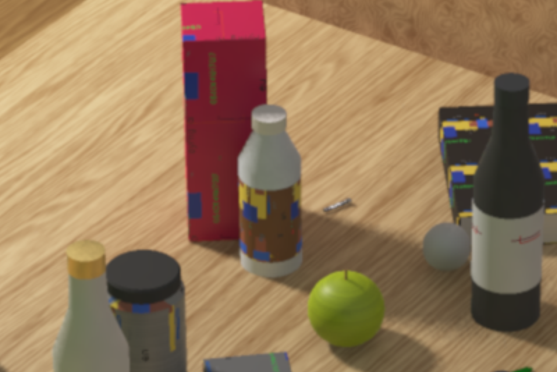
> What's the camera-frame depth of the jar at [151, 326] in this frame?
2.91 m
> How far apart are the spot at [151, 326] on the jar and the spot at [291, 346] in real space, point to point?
0.18 m
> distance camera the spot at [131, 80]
3.42 m
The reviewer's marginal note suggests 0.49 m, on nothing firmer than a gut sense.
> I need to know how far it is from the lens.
3.42 m
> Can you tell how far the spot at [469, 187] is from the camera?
3.19 m
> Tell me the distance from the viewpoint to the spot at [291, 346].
3.04 m
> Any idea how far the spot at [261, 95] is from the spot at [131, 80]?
0.34 m
